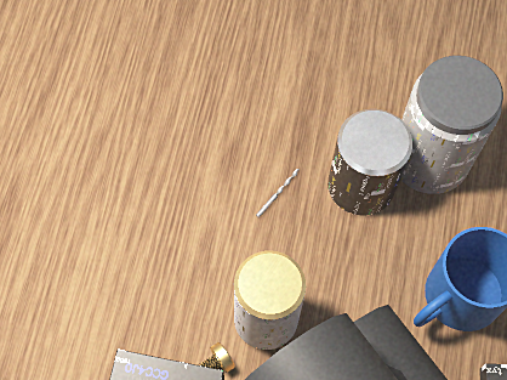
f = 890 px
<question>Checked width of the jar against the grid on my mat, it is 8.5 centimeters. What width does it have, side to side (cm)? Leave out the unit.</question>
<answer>8.5</answer>
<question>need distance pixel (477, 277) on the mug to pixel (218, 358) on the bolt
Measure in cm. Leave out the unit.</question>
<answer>28.7</answer>
